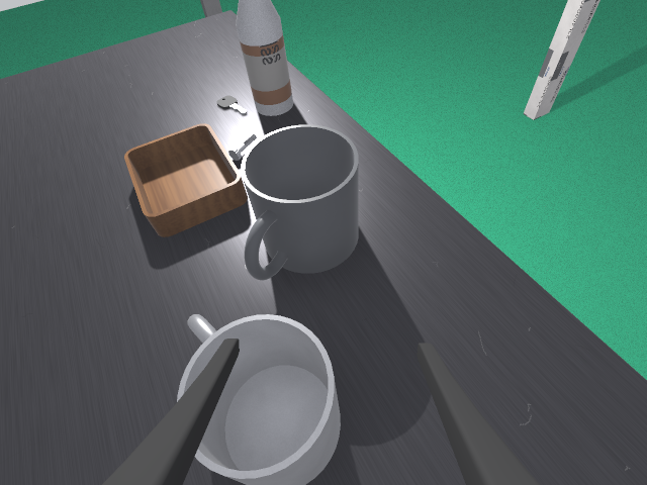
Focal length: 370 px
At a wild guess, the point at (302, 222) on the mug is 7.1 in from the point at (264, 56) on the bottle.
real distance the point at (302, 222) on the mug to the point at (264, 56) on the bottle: 9.5 in
